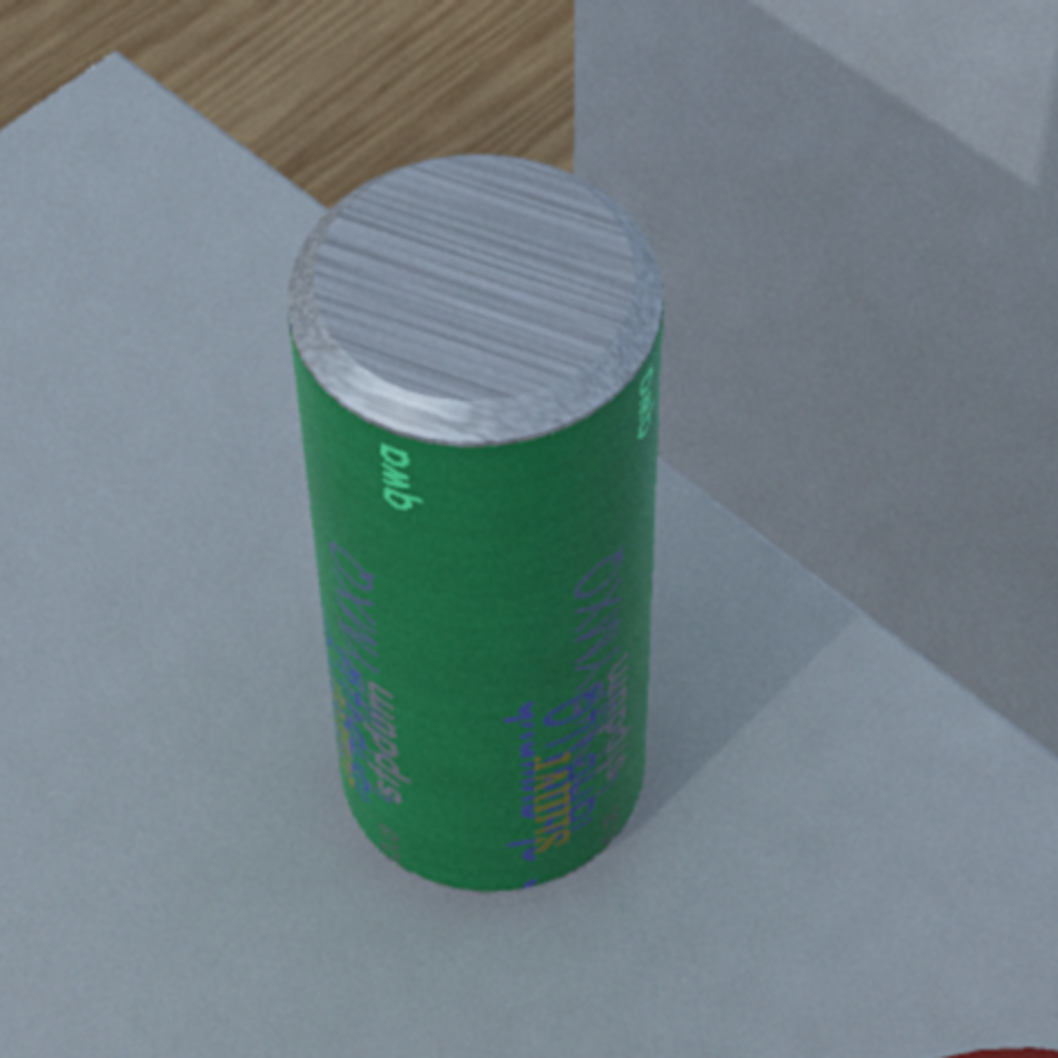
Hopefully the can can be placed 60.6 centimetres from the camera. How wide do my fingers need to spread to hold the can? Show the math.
Distance ≈ 46.2 cm
Opposite edges: (316, 543), (654, 504)
Size in the image = √((654 - 316)² + (543 - 504)²) = 340 px
Focal length ≈ 3090 px
Physical size = distance × size in the image / focal length = 46.2 × 340 / 3090 = 5.1 cm
